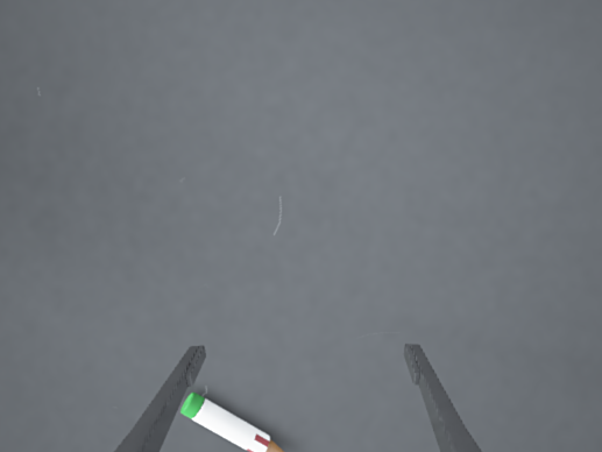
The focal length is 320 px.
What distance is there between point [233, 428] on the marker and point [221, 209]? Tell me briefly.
From point [233, 428] on the marker to point [221, 209] it is 17.3 centimeters.
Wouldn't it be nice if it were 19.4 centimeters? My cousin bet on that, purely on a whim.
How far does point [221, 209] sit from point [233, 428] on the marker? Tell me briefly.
The vector from point [233, 428] on the marker to point [221, 209] has a length of 17.3 centimeters.
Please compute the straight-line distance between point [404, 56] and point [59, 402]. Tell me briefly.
The 3D distance between point [404, 56] and point [59, 402] comes to 35.3 centimeters.
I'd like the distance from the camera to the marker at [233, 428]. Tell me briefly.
In camera coordinates, the marker at [233, 428] has a depth of 24.9 centimeters.
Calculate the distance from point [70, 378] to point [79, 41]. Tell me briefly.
A straight line from point [70, 378] to point [79, 41] would be 23.9 centimeters long.
